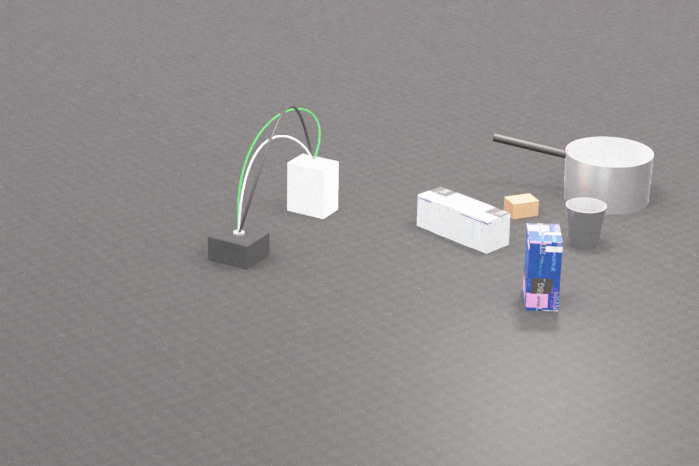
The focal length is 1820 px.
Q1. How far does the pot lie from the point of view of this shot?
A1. Roughly 4.09 m from the viewpoint.

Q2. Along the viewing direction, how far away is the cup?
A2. Roughly 3.89 m from the viewpoint.

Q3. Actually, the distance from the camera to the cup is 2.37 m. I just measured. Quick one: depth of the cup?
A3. You said it's 2.37 m.

